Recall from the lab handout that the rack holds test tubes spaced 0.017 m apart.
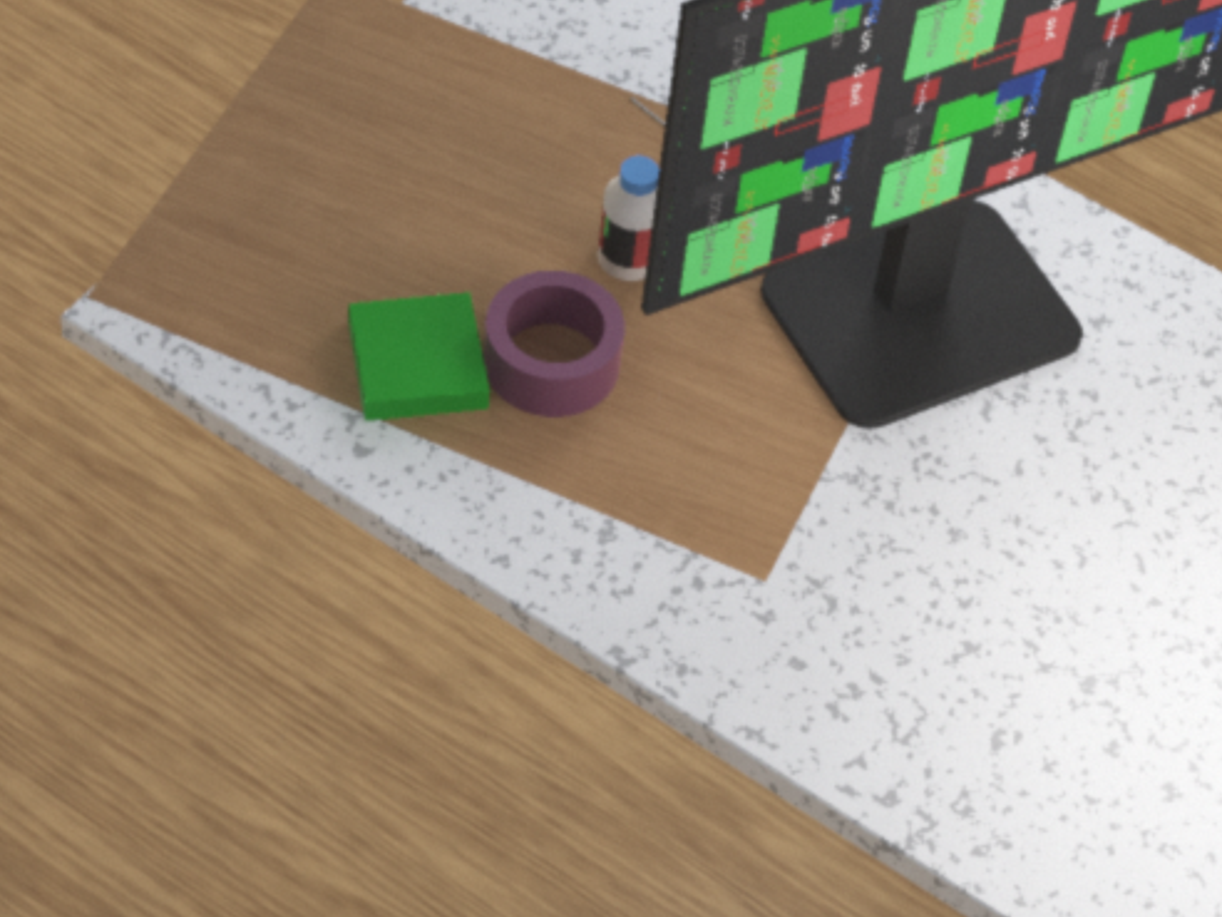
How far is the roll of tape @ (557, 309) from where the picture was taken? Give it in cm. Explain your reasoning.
Physical size ≈ 10.4 cm
Endpoints: (485, 344), (622, 344)
Size in pixels = 622 - 485 = 137 px
Focal length ≈ 3240 px
Distance from the camera = focal length × physical size / size in pixels = 3240 × 10.4 / 137 = 246.0 cm
